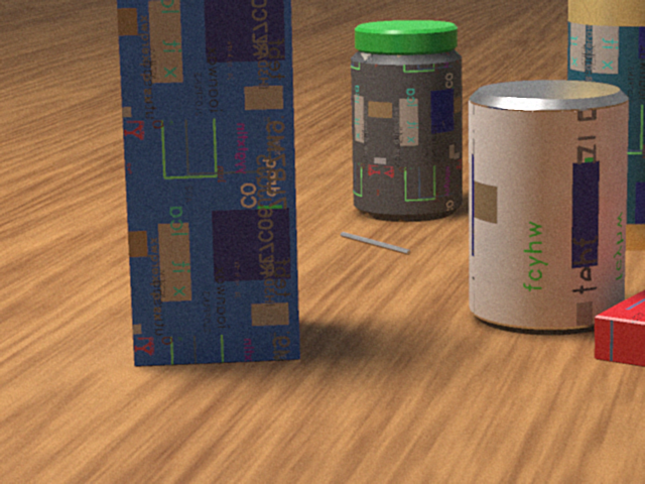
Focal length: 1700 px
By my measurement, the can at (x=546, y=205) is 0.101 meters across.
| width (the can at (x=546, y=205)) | 0.101 meters |
